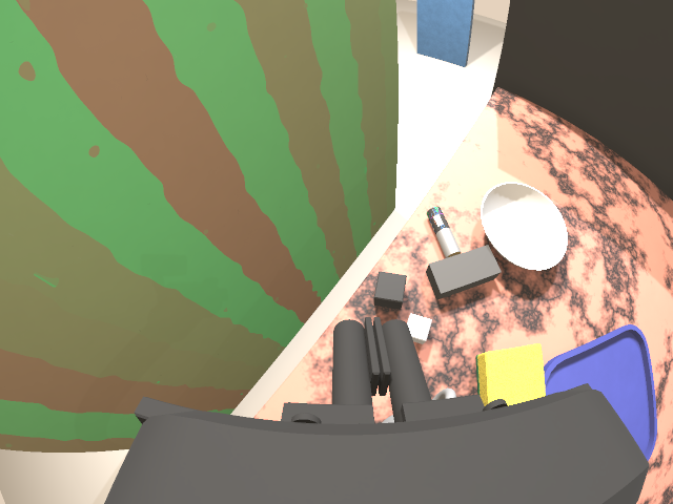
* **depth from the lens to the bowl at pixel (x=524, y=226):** 33.3 cm
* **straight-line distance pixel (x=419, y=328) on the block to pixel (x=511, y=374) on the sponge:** 11.6 cm
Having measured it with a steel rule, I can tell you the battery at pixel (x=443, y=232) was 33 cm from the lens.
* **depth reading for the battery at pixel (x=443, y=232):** 33 cm
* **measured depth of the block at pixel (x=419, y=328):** 27.9 cm
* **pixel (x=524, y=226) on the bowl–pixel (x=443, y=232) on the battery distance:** 13.4 cm
